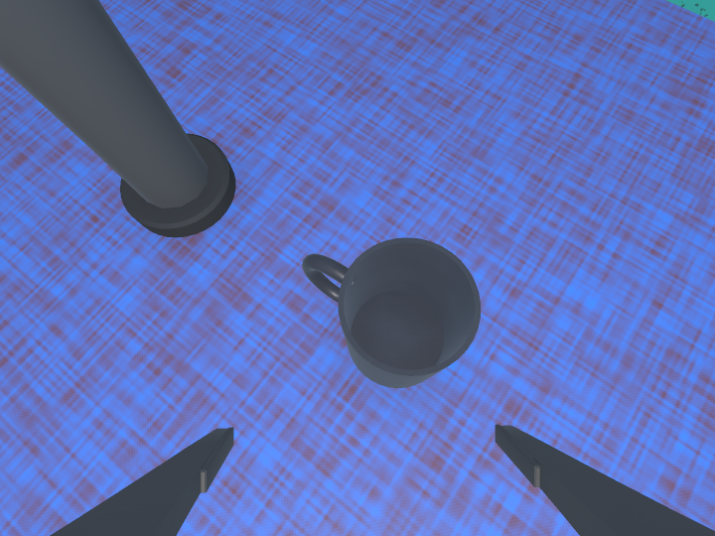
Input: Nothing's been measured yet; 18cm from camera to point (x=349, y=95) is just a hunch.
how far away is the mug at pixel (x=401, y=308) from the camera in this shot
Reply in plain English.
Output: Looks like 31.5cm.
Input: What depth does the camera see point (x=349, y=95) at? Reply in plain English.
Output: Roughly 38.7cm from the viewpoint.
